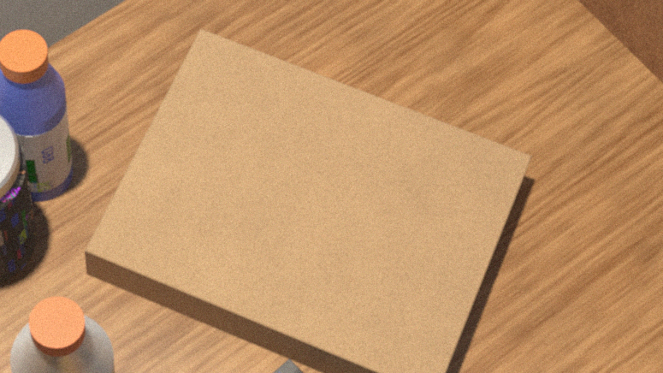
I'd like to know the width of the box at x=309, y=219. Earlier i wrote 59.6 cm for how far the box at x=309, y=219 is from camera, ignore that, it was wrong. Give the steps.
Distance: about 93.5 cm
Opposite edges: (140, 144), (479, 286)
Span in pixels = sqrt((479 - 140)^2 + (286 - 144)^2) = 368 px
Focal length: about 1400 px
Real span = distance * span in pixels / focal length = 93.5 * 368 / 1400 = 24.6 cm
